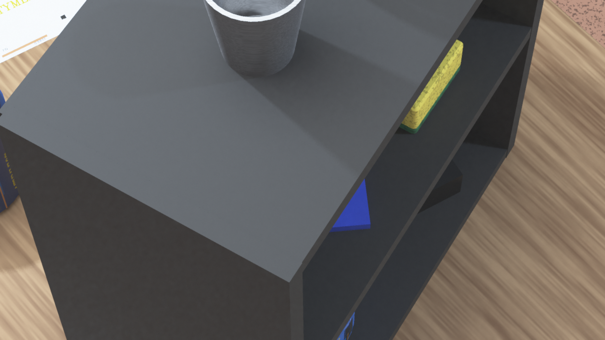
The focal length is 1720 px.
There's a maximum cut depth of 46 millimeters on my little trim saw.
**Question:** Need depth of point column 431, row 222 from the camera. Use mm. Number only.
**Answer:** 1421

